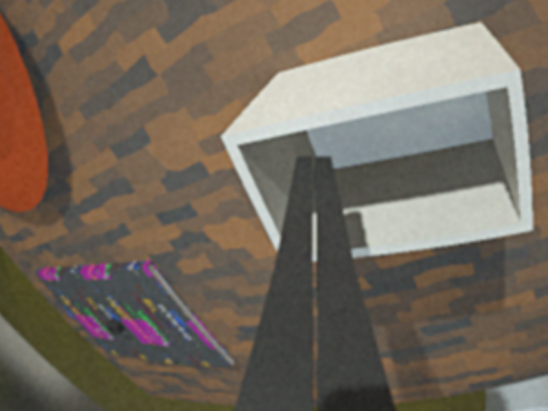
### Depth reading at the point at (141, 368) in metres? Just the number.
0.518

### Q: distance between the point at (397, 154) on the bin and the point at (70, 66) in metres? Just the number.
0.22

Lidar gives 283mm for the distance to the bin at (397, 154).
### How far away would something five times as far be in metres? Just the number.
1.415

